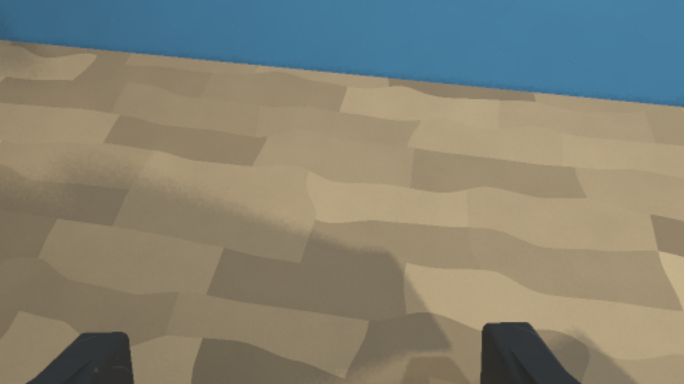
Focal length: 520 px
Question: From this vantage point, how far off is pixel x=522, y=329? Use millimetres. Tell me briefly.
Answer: The depth of pixel x=522, y=329 is 111 mm.

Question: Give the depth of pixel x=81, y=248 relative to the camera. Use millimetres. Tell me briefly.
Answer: The camera is separated from pixel x=81, y=248 by 162 mm.

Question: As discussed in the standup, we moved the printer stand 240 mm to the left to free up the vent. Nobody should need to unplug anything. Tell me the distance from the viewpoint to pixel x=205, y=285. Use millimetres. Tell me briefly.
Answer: The z-distance from the camera to pixel x=205, y=285 is 153 mm.

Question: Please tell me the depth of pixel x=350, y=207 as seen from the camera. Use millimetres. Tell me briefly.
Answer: The camera is separated from pixel x=350, y=207 by 171 mm.

